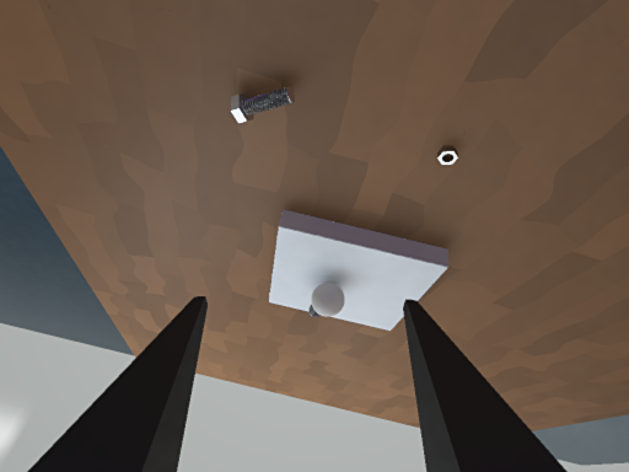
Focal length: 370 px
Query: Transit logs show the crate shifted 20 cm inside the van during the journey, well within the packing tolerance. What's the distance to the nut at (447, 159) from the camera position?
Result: 28.5 cm
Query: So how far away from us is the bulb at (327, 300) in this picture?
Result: 40.6 cm
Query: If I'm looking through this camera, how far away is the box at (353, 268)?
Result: 39.9 cm
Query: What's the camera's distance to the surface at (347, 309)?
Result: 48 cm
